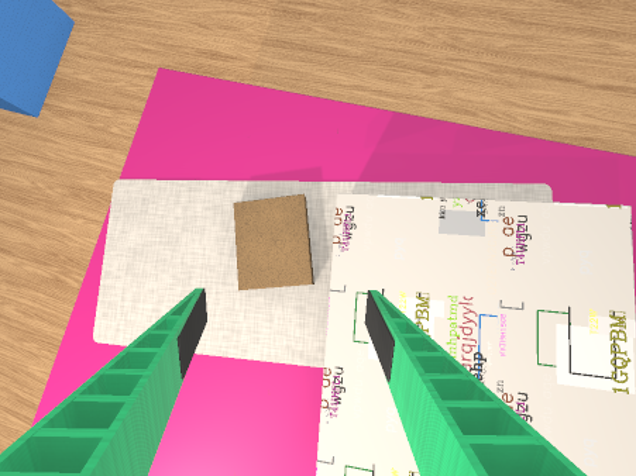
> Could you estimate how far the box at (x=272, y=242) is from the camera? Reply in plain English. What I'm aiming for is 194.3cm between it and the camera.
Estimated at 35.9cm.
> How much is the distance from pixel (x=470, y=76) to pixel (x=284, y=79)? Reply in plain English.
59.4cm
